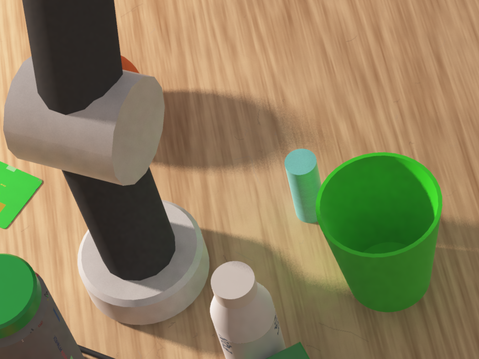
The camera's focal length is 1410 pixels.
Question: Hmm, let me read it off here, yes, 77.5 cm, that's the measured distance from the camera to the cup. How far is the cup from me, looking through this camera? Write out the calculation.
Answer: Depth ~ 77.5 cm (your figure)
No estimate is needed, so the answer is 77.5 cm.
